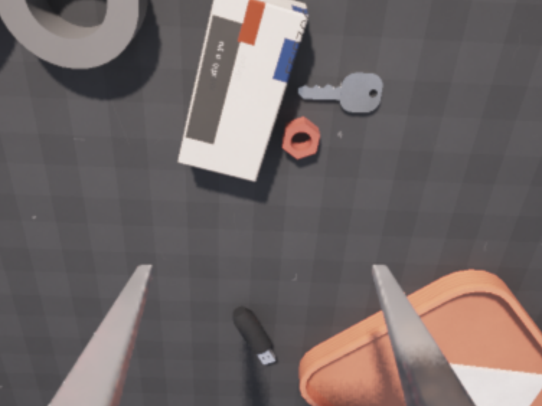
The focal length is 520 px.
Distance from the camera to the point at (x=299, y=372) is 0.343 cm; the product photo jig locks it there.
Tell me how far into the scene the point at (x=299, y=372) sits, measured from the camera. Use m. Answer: That 0.343 cm doesn't fit this picture. I'd estimate 0.343 m.
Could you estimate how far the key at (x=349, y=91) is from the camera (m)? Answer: That's 0.239 m.
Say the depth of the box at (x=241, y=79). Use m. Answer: Roughly 0.215 m from the viewpoint.
